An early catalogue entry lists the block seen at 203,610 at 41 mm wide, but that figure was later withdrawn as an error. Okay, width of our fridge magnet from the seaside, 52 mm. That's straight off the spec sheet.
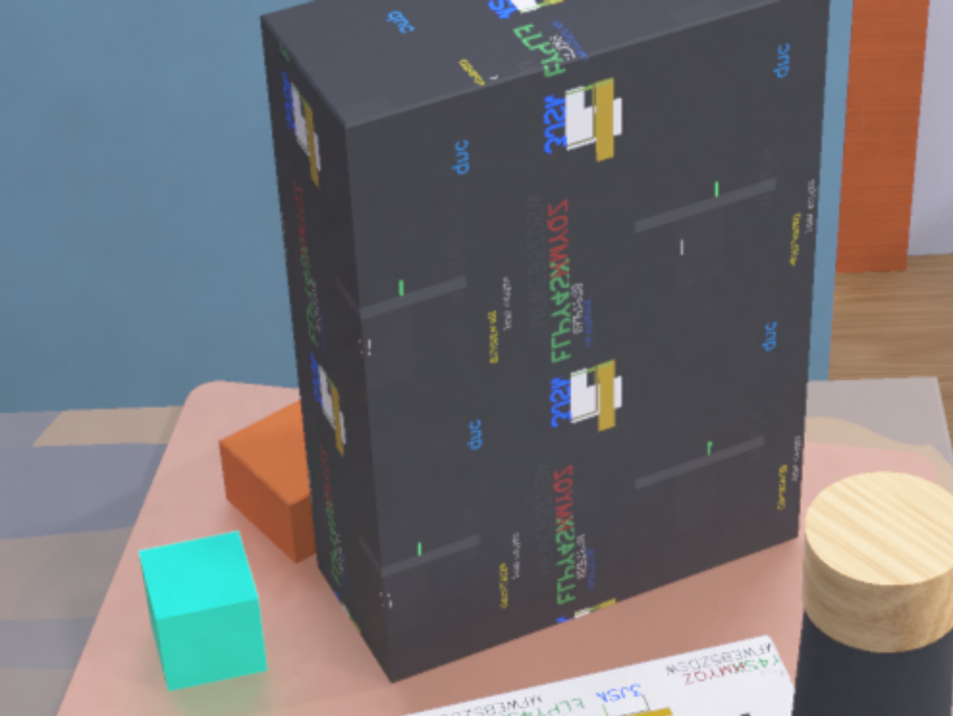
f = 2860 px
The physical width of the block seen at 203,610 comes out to 34 mm.
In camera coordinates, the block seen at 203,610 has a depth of 889 mm.
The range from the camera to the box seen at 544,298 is 831 mm.
